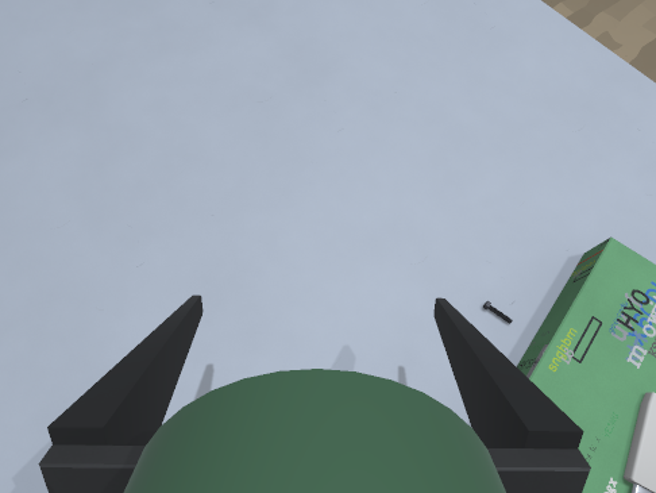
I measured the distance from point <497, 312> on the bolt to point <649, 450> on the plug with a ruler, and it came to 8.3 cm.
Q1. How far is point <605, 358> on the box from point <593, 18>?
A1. 146 cm

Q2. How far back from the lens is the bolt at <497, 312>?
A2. 22.9 cm

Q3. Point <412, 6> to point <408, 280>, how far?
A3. 21.6 cm

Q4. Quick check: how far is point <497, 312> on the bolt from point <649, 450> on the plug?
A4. 8.3 cm

